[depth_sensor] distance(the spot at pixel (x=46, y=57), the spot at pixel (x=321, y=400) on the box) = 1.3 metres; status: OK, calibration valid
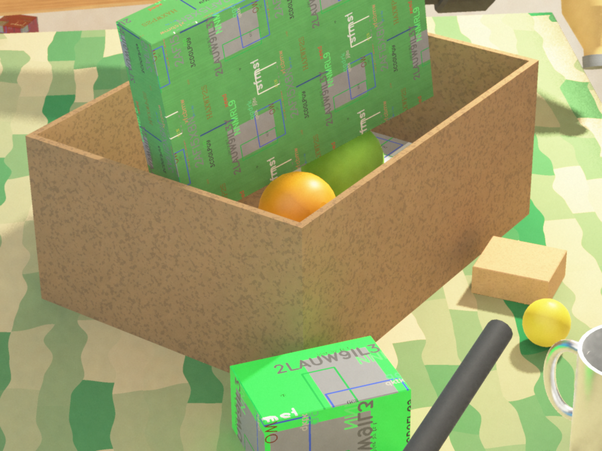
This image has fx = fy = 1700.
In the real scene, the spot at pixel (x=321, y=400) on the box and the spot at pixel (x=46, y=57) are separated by 1.3 metres, point to point.
